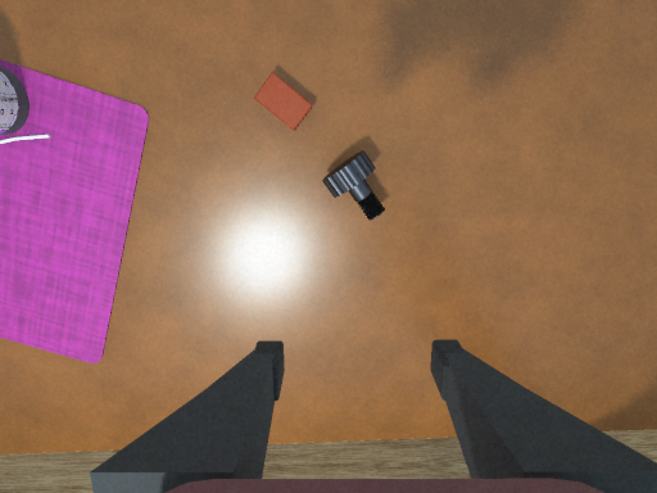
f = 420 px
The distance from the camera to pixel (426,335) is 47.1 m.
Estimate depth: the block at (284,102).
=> roughly 38.6 centimetres
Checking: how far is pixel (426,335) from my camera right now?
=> It looks closer to 47.1 centimetres, so I'd double-check that 47.1 m.
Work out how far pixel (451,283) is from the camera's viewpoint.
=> roughly 45.3 centimetres
